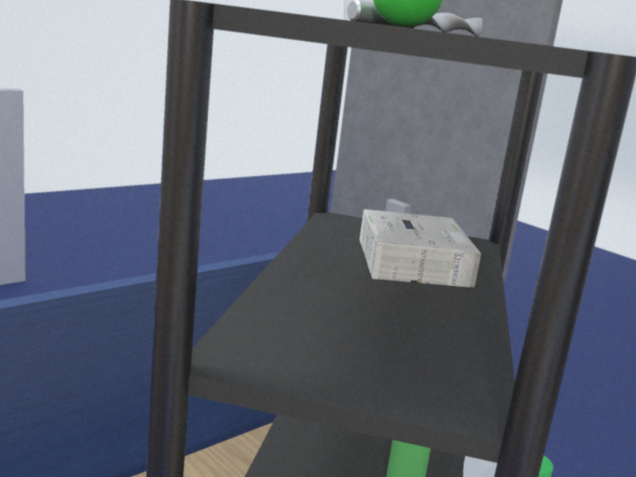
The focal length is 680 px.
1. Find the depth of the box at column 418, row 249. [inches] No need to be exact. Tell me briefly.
Approximately 18 in.
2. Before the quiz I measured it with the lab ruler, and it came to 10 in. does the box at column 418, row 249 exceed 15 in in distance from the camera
No
